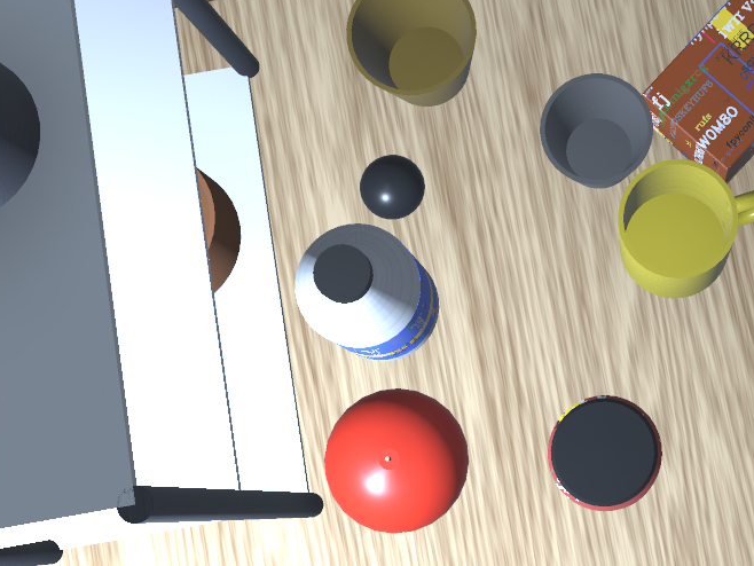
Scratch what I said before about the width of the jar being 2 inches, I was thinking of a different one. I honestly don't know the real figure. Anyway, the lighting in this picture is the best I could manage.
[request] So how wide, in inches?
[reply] approx. 2.4 inches
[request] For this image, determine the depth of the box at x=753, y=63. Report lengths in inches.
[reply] approx. 47.6 inches
